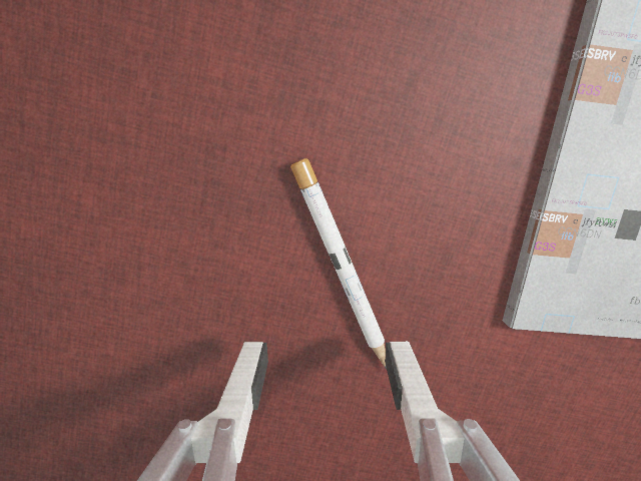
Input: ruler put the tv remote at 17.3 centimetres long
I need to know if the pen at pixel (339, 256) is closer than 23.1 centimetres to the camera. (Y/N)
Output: Y.
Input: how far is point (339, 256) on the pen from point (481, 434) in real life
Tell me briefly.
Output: 9.9 centimetres
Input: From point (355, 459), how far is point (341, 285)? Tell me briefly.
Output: 12.5 centimetres
